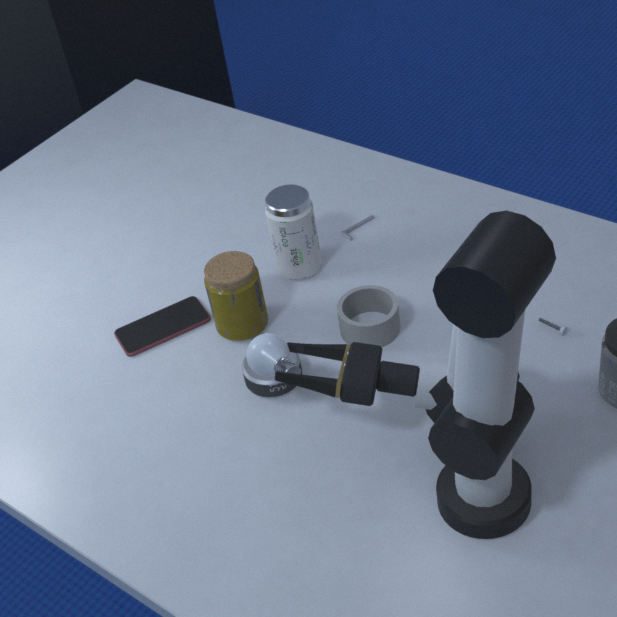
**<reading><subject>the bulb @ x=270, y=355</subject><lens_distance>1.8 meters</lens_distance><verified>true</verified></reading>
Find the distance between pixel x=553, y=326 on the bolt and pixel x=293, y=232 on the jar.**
0.56 meters

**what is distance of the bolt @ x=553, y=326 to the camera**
2.02 meters

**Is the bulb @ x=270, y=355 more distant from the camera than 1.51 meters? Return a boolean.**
true

